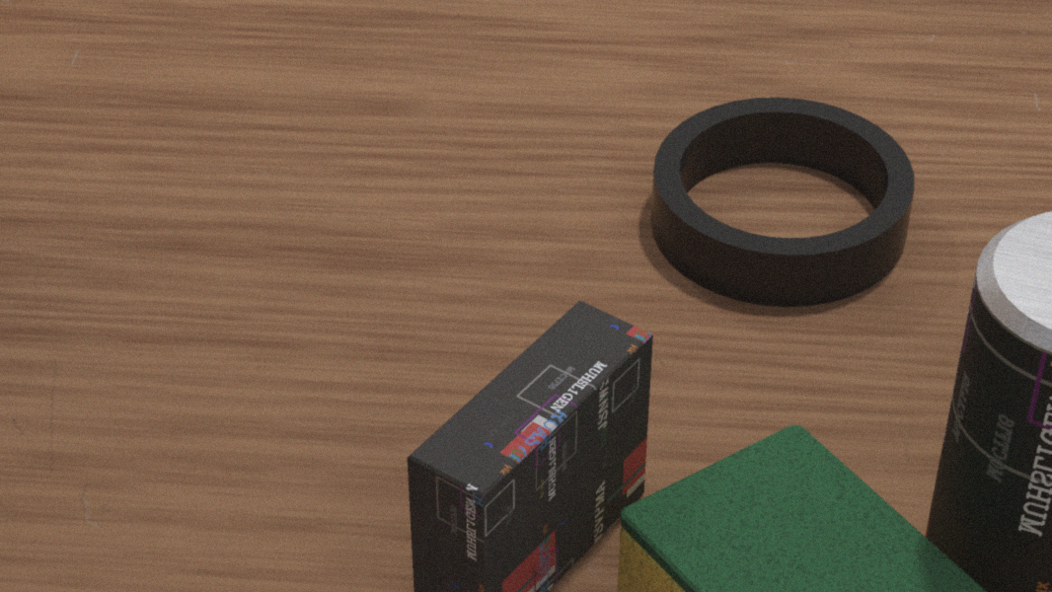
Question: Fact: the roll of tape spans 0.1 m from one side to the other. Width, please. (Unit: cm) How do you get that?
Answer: True size ≈ 10.0 cm (from the question)
There's nothing to calculate: the width is 10.0 cm.
